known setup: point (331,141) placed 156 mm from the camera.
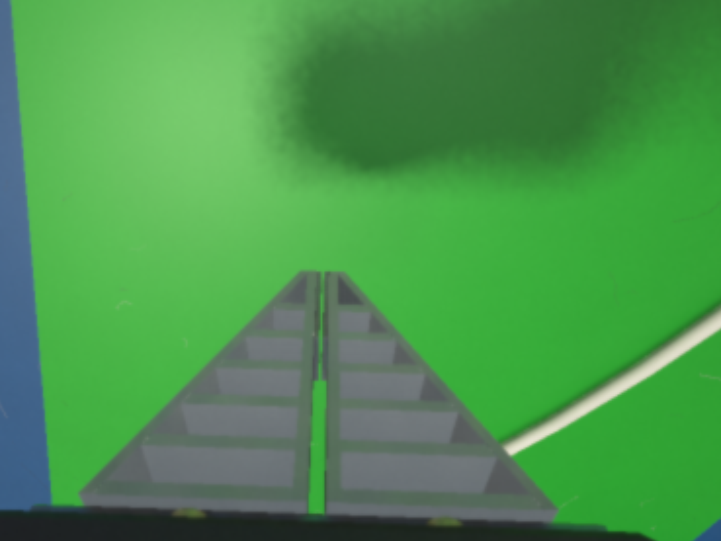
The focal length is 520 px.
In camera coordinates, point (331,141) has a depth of 156 mm.
